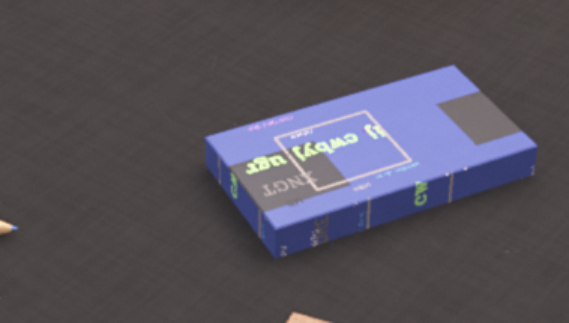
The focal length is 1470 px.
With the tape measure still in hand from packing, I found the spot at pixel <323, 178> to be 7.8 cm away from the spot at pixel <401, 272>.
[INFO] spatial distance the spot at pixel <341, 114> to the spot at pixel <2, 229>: 22.7 cm
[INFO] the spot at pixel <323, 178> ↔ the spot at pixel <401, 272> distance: 7.8 cm
